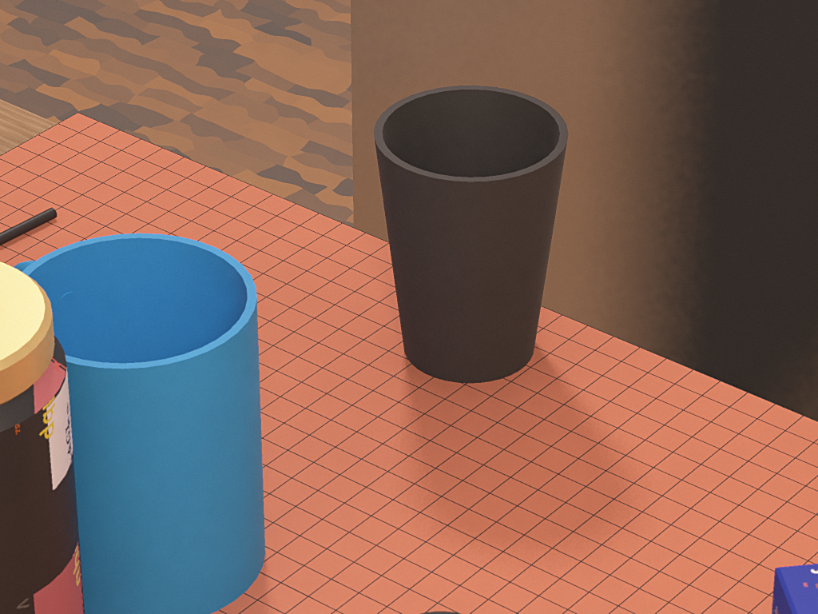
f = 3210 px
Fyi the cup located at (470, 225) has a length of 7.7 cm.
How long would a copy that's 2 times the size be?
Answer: 15.4 cm
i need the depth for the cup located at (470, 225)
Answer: roughly 80.7 cm
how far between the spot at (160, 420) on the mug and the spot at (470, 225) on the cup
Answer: roughly 11.9 cm
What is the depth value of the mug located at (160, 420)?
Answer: roughly 72.4 cm
